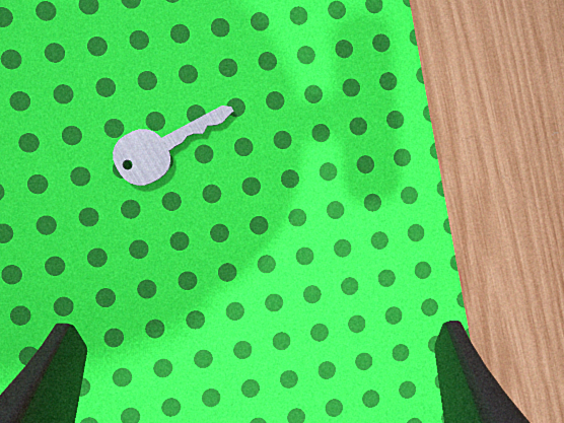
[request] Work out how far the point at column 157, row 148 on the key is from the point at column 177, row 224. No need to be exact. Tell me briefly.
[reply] ~3 cm
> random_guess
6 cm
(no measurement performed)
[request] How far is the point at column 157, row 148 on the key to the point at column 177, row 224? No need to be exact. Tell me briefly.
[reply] roughly 3 cm
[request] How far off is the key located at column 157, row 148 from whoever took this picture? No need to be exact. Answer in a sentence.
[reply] I'd say 20 cm.
